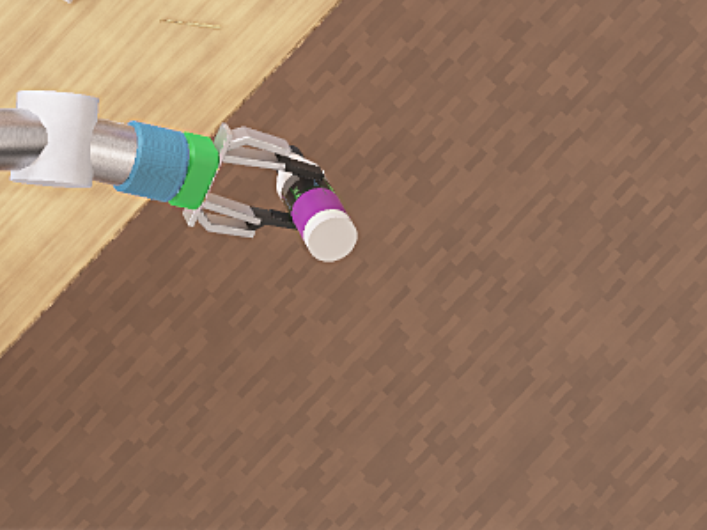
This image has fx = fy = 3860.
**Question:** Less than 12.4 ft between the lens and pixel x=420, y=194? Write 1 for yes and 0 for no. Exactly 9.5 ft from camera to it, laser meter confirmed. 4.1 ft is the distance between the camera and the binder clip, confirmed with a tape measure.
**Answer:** 1.

